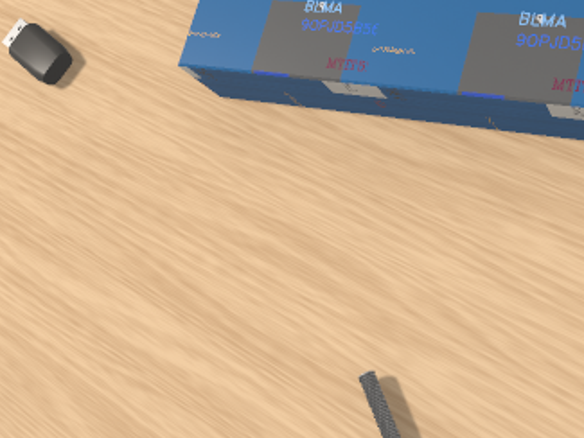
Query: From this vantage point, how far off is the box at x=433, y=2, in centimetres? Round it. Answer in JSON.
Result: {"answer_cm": 27}
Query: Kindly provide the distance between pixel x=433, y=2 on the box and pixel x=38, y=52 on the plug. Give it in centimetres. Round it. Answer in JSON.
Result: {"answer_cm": 19}
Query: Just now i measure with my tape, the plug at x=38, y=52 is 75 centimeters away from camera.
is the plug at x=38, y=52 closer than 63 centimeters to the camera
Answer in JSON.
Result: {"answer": false}
